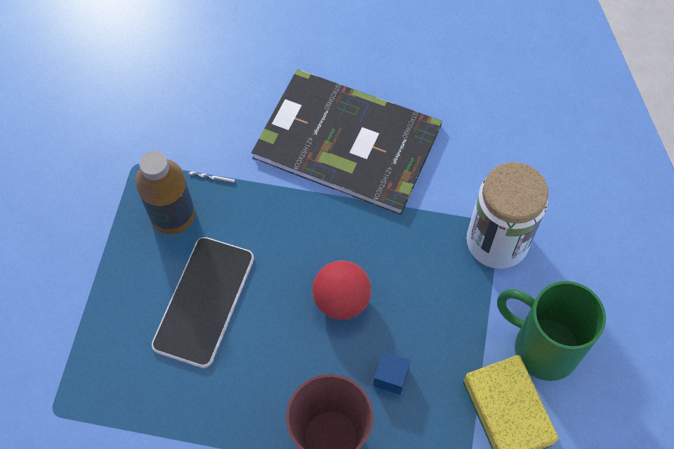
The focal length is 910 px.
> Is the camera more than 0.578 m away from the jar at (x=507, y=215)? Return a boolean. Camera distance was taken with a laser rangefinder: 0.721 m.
true
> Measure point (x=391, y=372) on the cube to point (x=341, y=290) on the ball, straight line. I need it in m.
0.079
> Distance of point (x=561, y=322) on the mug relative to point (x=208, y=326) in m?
0.301
